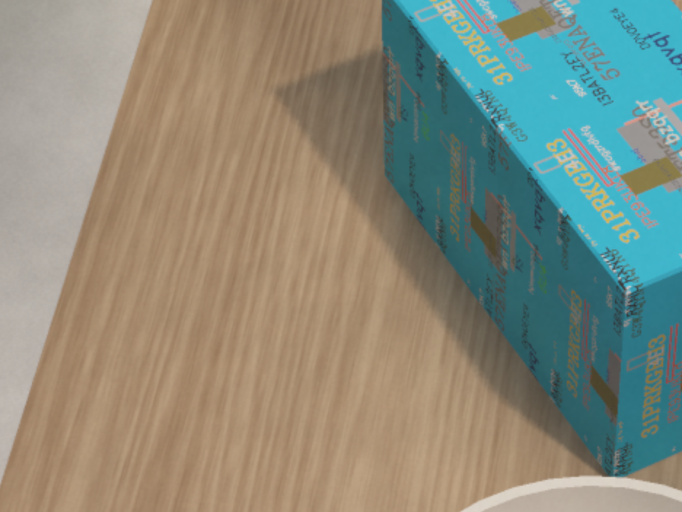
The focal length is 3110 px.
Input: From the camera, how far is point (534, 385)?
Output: 32.7 inches
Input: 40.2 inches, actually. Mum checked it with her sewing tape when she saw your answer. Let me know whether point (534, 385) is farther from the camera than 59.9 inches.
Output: no
